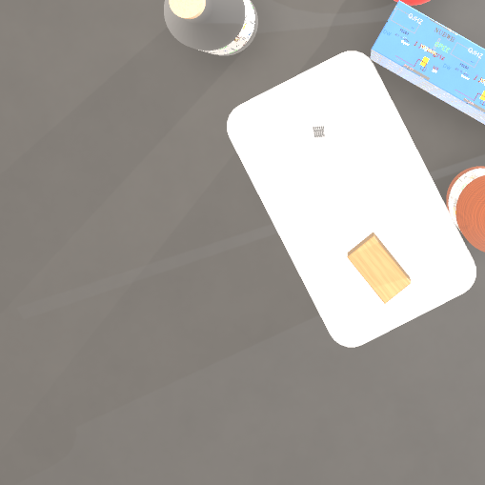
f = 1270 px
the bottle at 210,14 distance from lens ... 1.178 meters
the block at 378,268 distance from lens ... 1.217 meters
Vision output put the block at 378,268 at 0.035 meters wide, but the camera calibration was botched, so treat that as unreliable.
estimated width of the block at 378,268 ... 0.034 meters
